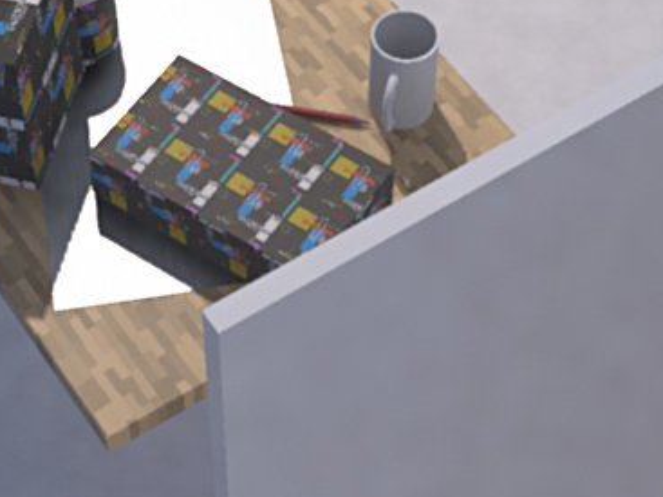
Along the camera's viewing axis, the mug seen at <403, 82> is 6 feet out.
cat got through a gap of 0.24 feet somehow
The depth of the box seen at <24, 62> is 6 feet.
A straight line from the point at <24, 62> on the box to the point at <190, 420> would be 3 feet long.
